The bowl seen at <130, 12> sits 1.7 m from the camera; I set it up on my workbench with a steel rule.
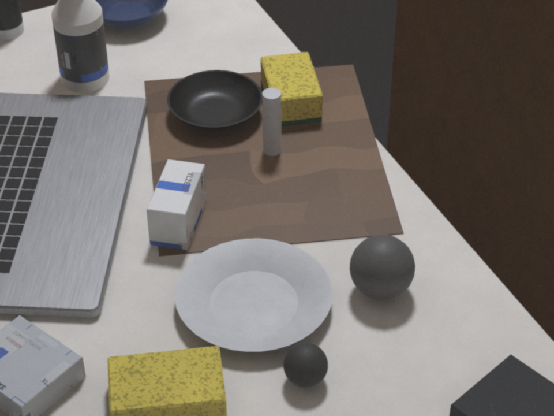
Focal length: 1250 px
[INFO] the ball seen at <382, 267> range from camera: 1.25 m
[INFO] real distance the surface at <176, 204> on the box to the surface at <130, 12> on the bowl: 0.46 m
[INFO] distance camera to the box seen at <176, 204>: 1.33 m
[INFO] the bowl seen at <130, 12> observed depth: 1.7 m
